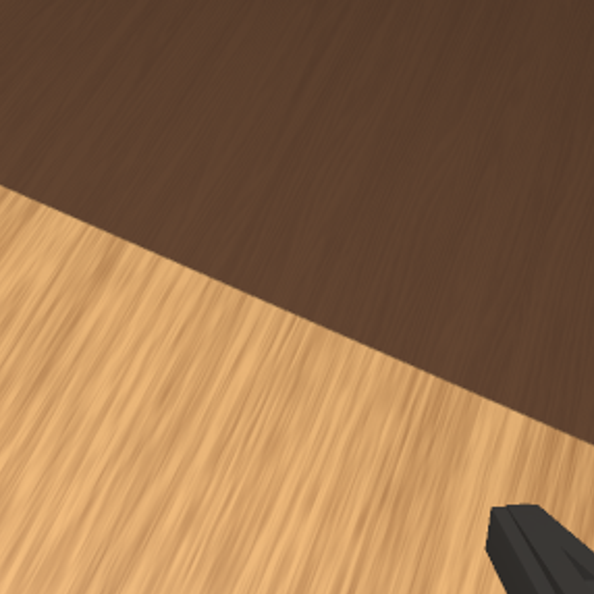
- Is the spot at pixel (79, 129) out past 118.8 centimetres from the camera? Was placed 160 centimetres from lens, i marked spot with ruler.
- yep
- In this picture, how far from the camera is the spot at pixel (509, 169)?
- 172.9 centimetres
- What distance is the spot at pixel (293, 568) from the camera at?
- 44.1 centimetres
